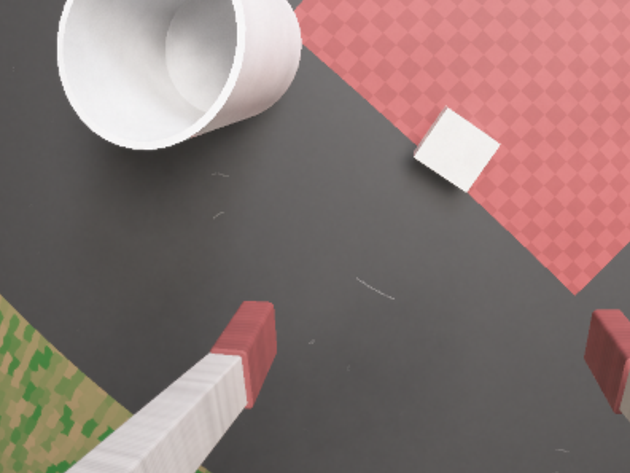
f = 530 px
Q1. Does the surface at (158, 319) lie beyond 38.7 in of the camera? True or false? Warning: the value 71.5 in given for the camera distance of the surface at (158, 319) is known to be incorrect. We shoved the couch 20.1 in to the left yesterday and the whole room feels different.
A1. false

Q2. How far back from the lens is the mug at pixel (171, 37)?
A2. about 10.9 in

